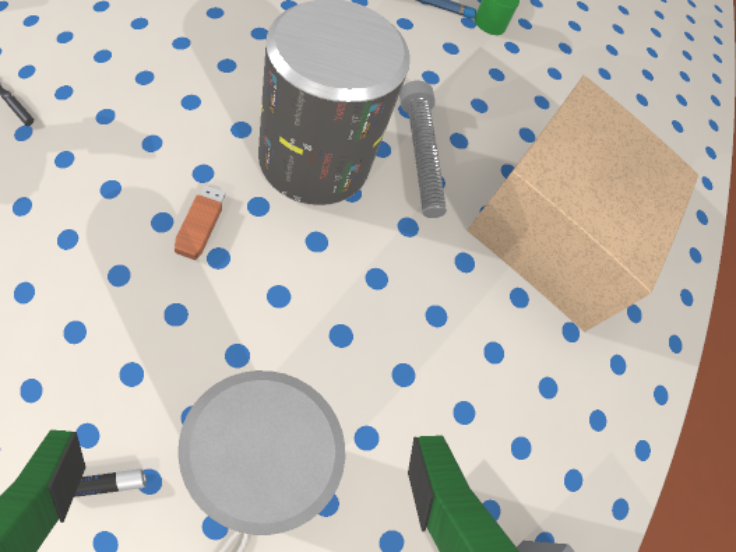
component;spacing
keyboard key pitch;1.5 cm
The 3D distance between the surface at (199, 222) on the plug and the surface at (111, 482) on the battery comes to 15.7 cm.
